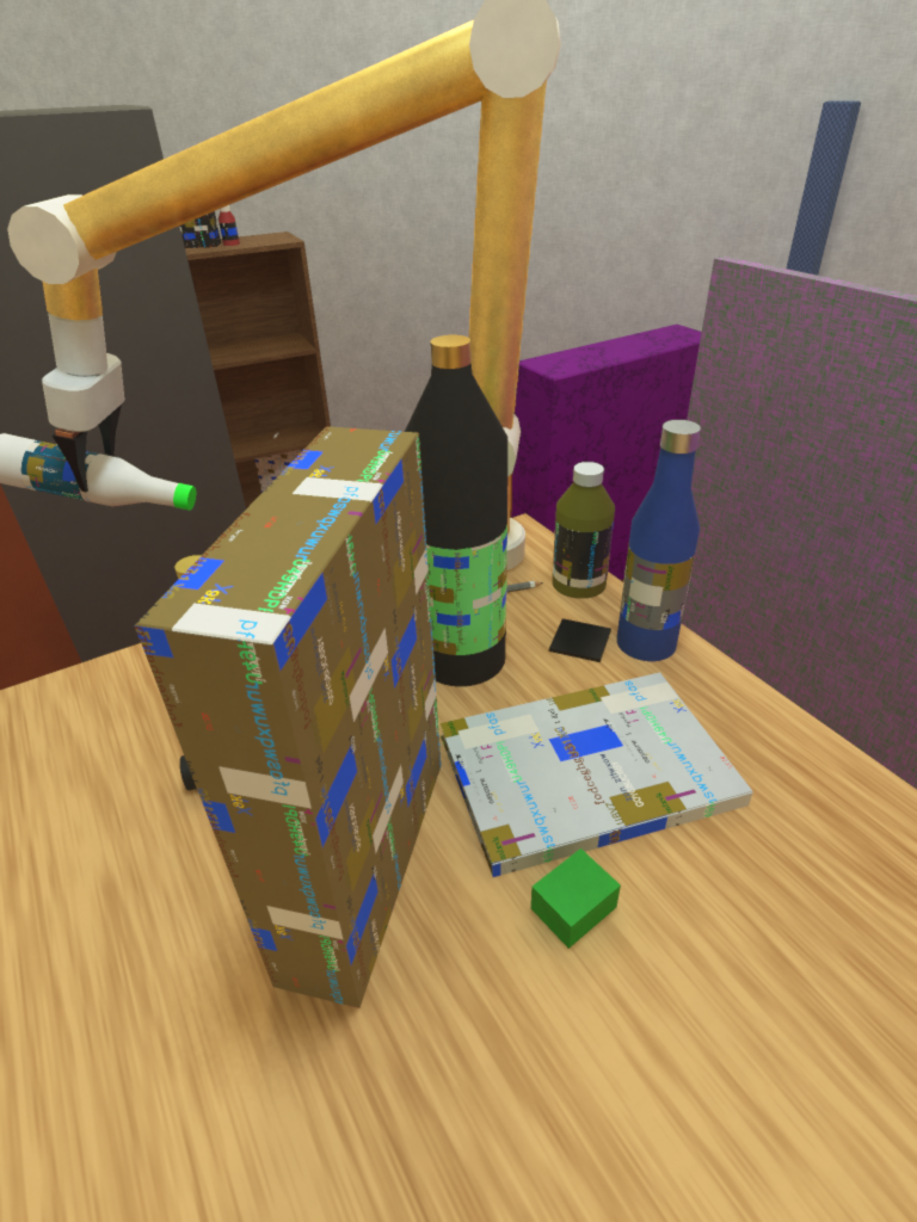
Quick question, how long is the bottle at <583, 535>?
~14.9 centimetres
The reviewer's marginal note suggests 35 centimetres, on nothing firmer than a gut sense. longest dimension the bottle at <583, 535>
~14.9 centimetres
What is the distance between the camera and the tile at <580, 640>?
~73.2 centimetres
